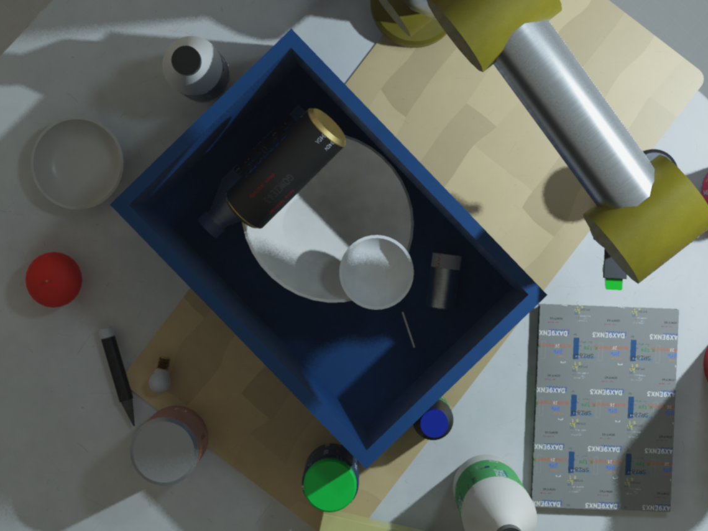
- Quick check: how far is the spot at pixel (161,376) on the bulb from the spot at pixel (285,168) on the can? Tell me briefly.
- approx 0.32 metres
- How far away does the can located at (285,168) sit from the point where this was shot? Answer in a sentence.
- The depth is 1.54 metres.
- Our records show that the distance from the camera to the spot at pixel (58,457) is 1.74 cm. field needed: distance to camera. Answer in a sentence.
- Roughly 1.74 metres. The 1.74 cm figure must have the wrong number or unit.
